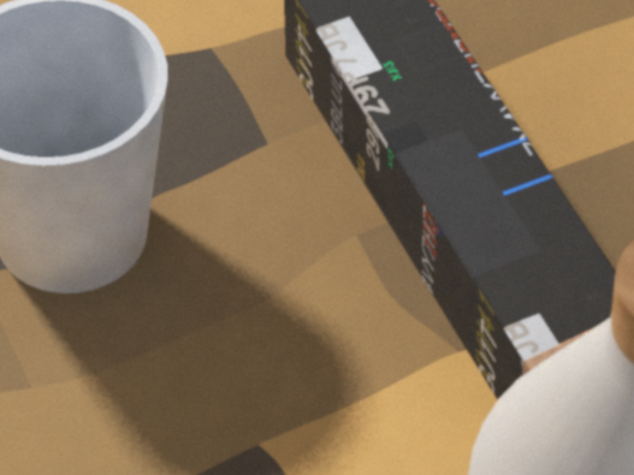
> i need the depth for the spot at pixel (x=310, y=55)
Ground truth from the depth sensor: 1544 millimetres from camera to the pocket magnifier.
1073 millimetres
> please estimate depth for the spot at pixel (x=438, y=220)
1003 millimetres
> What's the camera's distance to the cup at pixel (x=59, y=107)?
1045 millimetres
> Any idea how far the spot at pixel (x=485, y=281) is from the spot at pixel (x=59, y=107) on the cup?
163 millimetres
